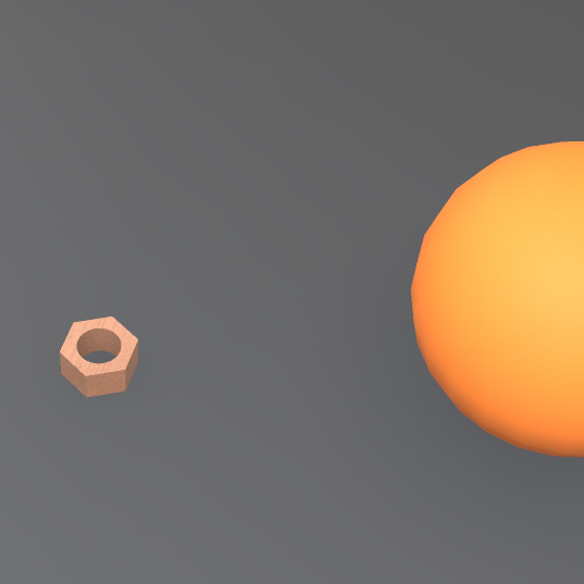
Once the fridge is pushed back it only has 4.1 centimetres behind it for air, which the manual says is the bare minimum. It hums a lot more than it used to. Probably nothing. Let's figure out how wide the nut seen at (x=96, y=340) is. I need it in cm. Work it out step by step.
Distance from the camera ≈ 37.5 cm
Edges: (61, 362), (137, 350)
Span in pixels = √((137 - 61)² + (362 - 350)²) = 77 px
Focal length ≈ 1360 px
Real span = distance from the camera × span in pixels / focal length = 37.5 × 77 / 1360 = 2.1 cm
